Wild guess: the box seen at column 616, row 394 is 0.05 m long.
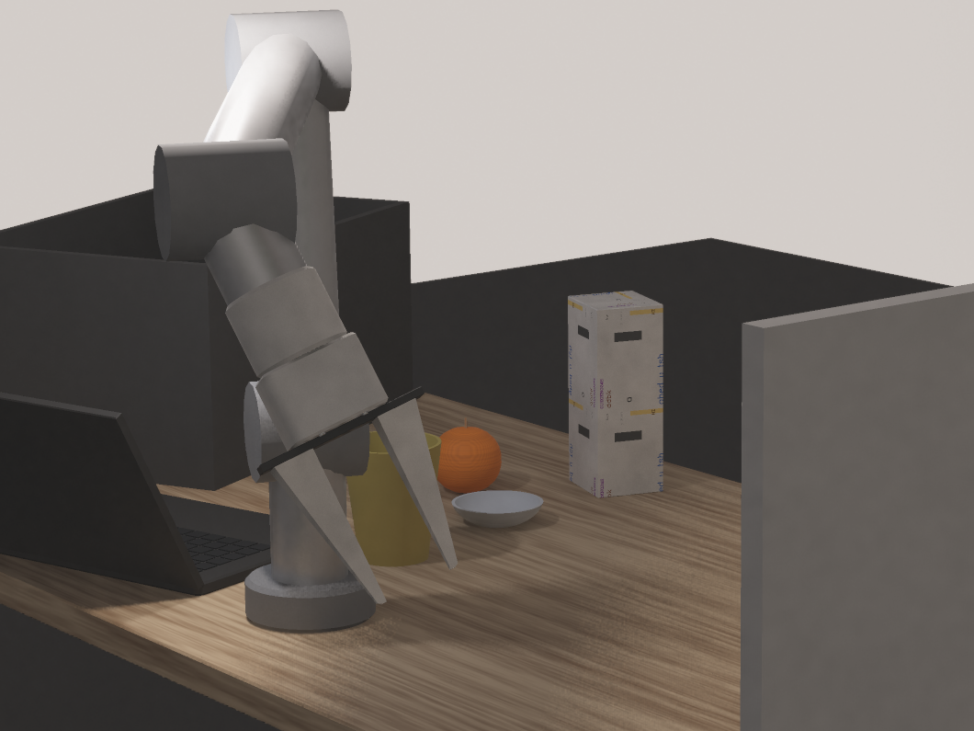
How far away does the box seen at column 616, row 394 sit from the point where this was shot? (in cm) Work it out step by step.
True size ≈ 19.2 cm
Opposite edges: (615, 292), (616, 496)
Size in the image = sqrt((616 - 615)^2 + (496 - 292)^2) = 204 px
Focal length ≈ 3290 px
Distance = focal length * true size / size in the image = 3290 * 19.2 / 204 = 309.6 cm
